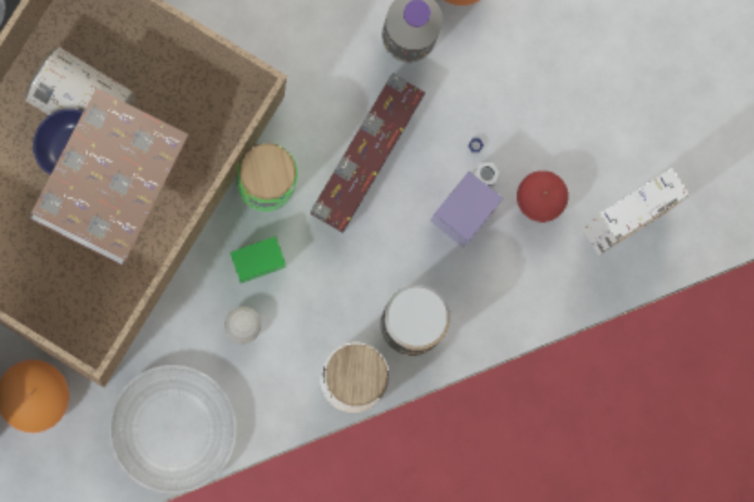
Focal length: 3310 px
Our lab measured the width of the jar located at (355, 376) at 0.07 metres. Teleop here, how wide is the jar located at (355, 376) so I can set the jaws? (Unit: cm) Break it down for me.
Physical size ≈ 7.0 cm, as given
So the width is 7.0 cm.
